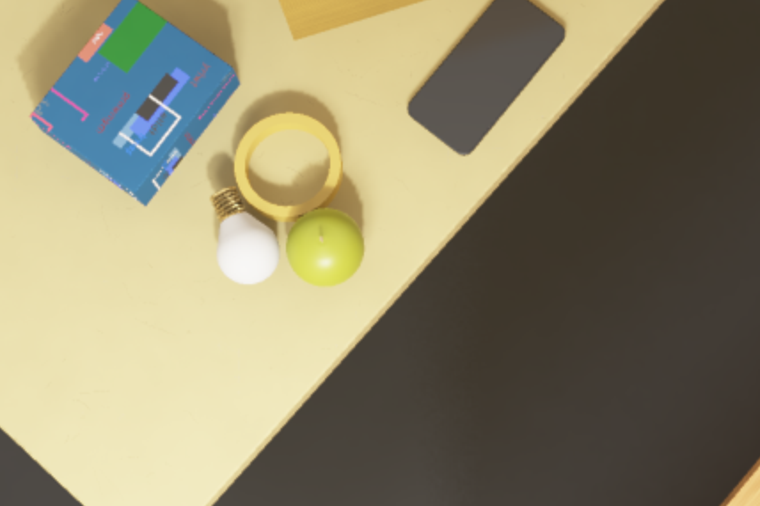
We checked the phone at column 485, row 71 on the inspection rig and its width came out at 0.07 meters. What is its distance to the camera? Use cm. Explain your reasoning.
Real size ≈ 7.0 cm (as stated)
Endpoints: (456, 46), (517, 96)
Apparent size = √((517 − 456)² + (96 − 46)²) = 79 px
Focal length ≈ 2290 px
Distance = focal length × real size / apparent size = 2290 × 7.0 / 79 = 202.9 cm
